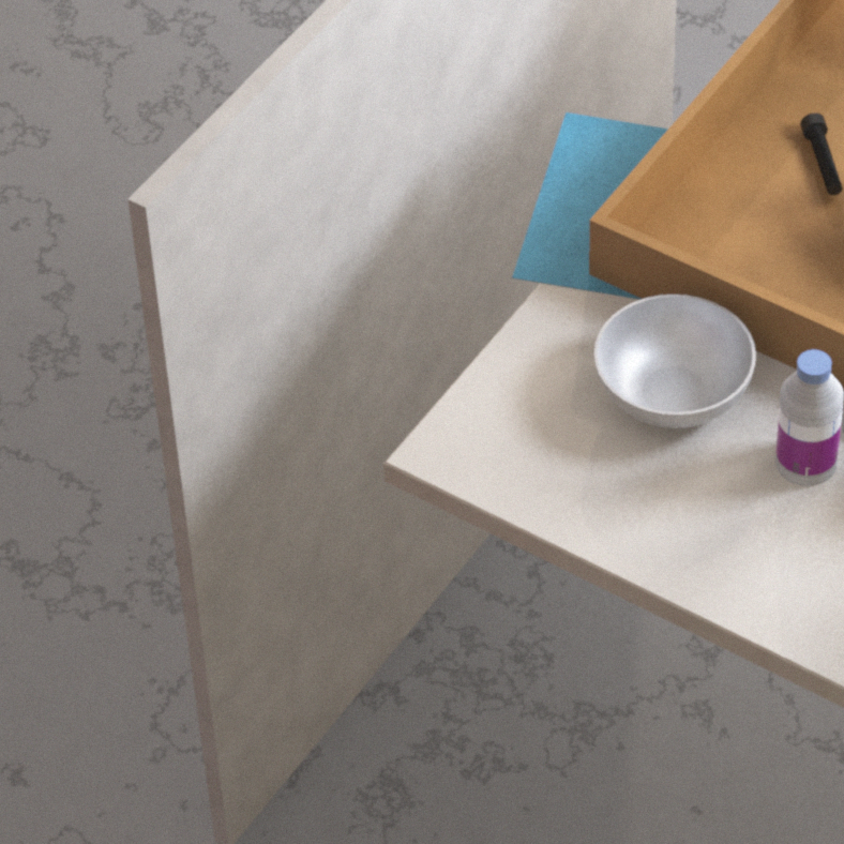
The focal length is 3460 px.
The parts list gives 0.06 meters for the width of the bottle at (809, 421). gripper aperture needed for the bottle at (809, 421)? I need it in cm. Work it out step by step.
Real size: about 6.0 cm (from the question)
No estimate is needed, so the answer is 6.0 cm.
